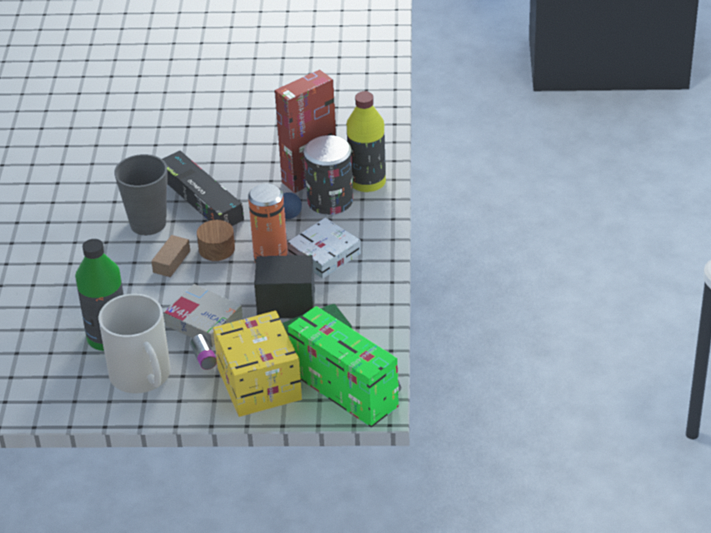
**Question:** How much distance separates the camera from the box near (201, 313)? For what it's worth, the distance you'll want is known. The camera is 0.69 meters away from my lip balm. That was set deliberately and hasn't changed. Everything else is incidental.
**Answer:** 2.7 meters

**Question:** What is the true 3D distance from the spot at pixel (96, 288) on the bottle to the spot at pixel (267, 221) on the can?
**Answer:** 0.3 meters

